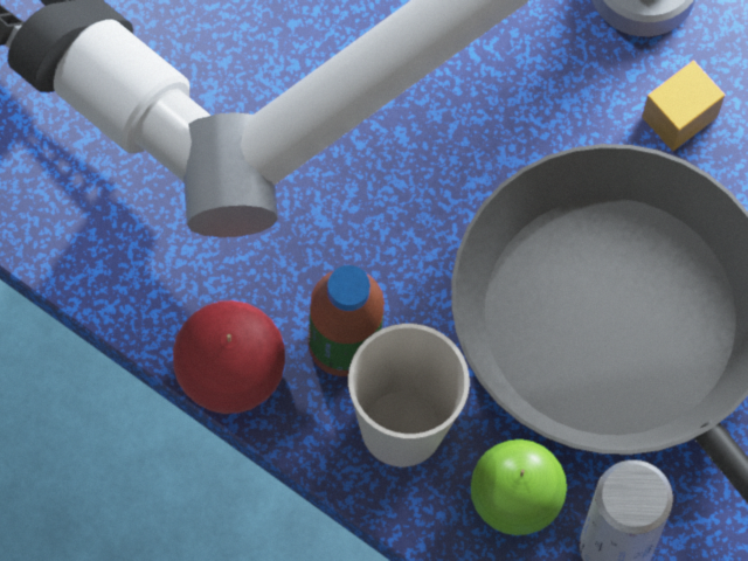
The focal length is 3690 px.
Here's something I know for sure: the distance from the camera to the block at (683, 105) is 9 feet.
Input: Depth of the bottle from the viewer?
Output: about 8.6 feet
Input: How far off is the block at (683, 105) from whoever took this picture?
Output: 9 feet
